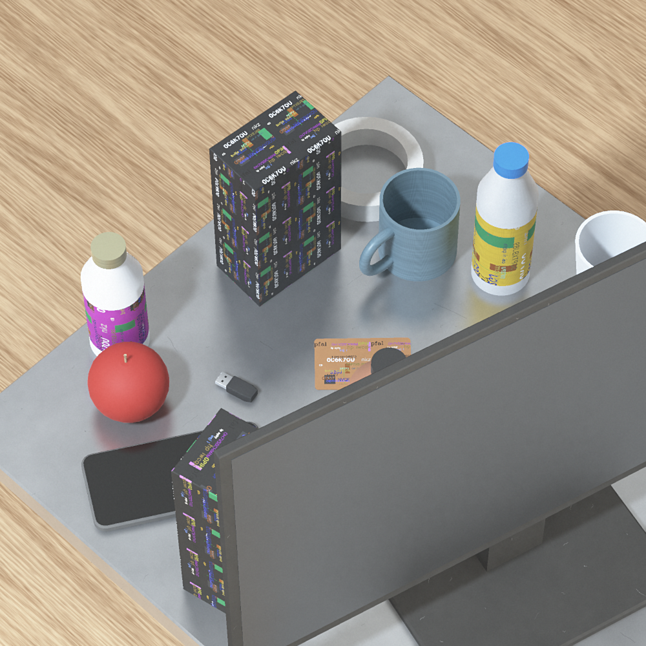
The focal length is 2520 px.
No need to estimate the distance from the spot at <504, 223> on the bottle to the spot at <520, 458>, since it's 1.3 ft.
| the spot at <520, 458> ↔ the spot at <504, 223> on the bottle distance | 1.3 ft |
